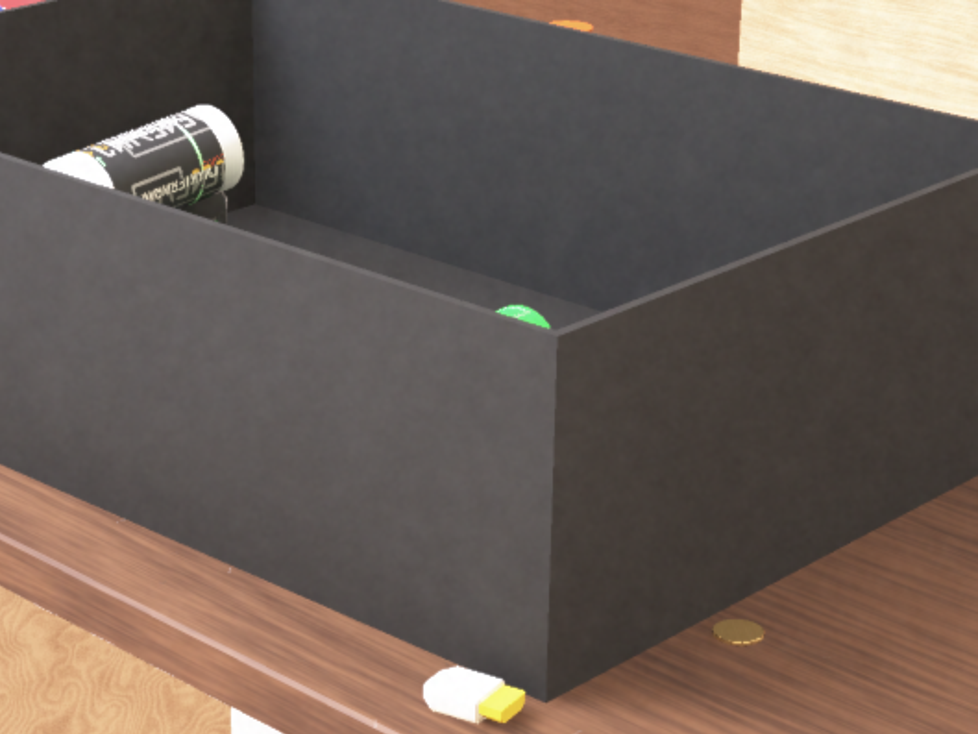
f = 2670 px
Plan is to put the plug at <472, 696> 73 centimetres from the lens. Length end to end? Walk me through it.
Distance from the camera ~ 114.6 cm
Edge pixels: (425, 683), (518, 710)
Size in pixels = sqrt((518 - 425)**2 + (710 - 683)**2) = 97 px
Real size = distance from the camera * size in pixels / focal length = 114.6 * 97 / 2670 = 4.2 cm
